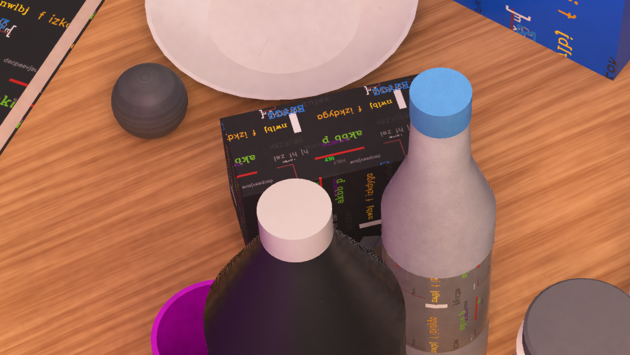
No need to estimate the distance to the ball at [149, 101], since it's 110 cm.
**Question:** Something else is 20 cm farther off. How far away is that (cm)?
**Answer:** 130 cm

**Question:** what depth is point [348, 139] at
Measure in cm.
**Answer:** 103.1 cm

